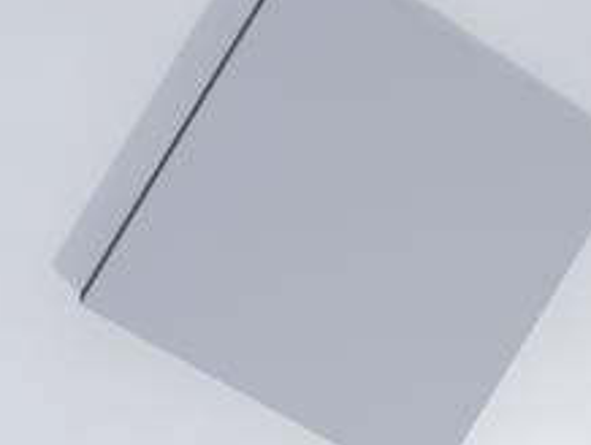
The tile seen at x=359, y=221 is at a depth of 25.5 cm.
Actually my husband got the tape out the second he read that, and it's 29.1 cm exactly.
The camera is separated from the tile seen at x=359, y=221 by 29.1 cm.
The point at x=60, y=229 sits 29.1 cm from the camera.
